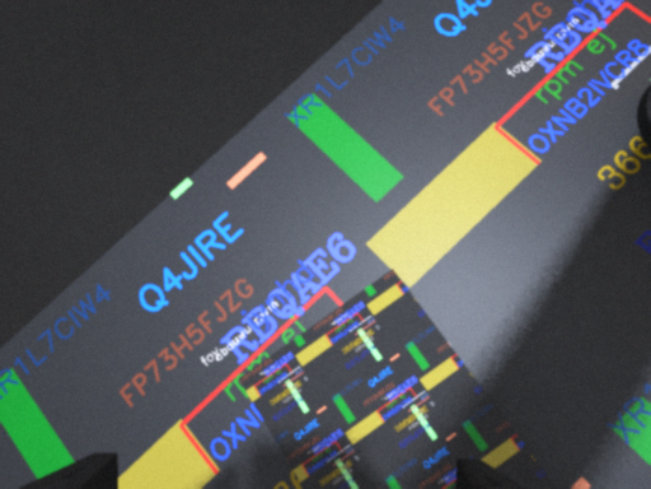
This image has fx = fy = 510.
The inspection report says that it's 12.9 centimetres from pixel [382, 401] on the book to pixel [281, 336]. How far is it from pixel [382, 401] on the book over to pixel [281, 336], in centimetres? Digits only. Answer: 12.9
